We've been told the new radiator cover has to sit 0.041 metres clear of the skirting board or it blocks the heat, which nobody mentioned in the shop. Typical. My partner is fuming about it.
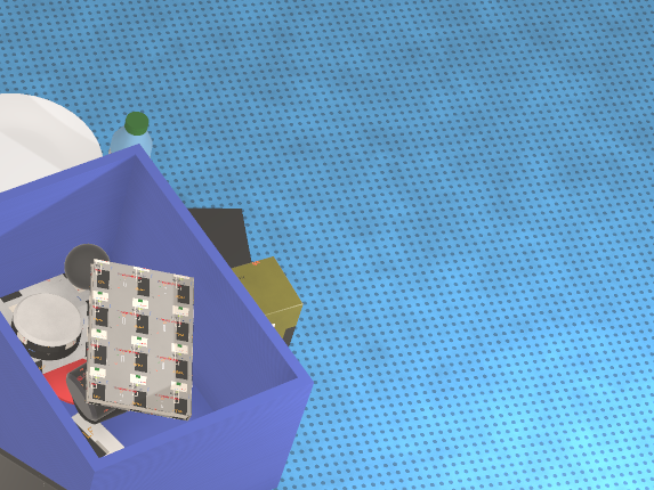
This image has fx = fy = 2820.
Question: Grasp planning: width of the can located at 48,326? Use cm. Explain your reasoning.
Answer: Distance from the camera ≈ 335.9 cm
Opposite edges: (12, 320), (80, 333)
Span in pixels = √((80 - 12)² + (333 - 320)²) = 69 px
True span = distance from the camera · span in pixels / focal length = 335.9 · 69 / 2820 = 8.2 cm
